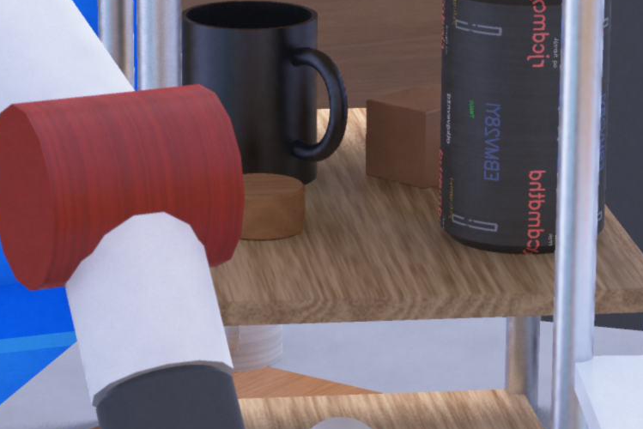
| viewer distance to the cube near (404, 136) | 1.68 m |
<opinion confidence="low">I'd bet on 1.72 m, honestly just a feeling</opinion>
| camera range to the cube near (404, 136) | 1.68 m |
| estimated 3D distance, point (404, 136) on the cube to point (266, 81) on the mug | 0.08 m |
